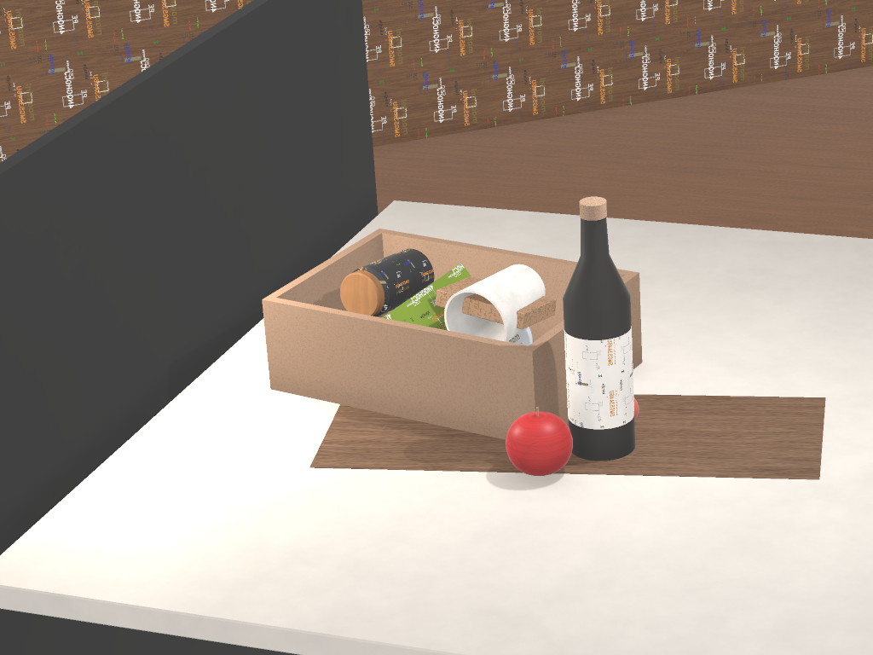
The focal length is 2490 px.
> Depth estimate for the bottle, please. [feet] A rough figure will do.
The range from the camera to the bottle is 9ft.
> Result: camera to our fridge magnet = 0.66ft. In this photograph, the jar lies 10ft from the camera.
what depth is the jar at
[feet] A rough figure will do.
Measured from the camera, the jar is 10ft away.
